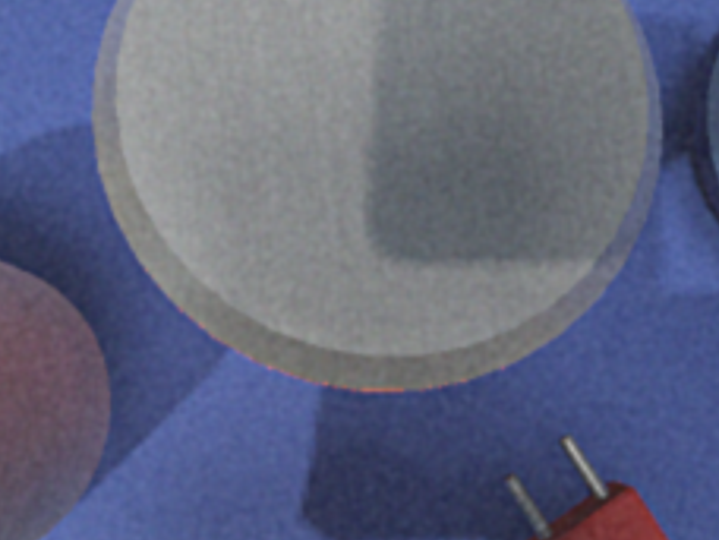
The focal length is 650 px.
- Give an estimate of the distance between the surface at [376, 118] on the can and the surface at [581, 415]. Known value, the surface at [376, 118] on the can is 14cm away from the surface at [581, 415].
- 14cm.
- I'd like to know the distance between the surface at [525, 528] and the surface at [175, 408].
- Approximately 10.4cm.
